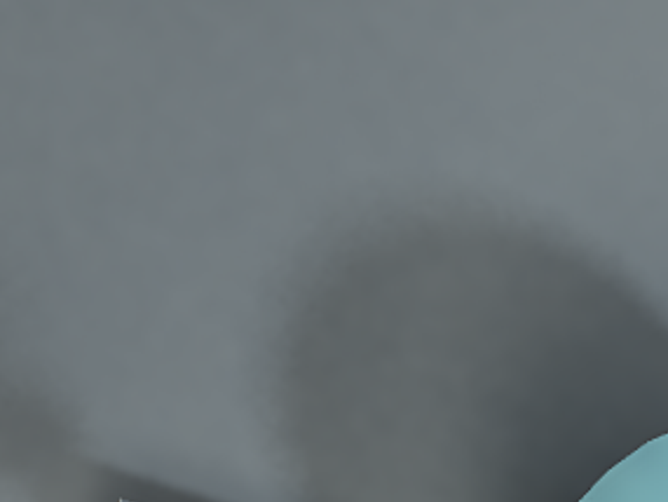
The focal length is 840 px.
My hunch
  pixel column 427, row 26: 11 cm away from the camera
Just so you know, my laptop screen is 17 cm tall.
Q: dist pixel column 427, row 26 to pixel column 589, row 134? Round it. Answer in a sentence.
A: Measured point to point, pixel column 427, row 26 and pixel column 589, row 134 are 3 cm apart.
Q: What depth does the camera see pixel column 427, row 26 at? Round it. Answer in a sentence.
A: The distance between the lens and pixel column 427, row 26 is 15 cm.
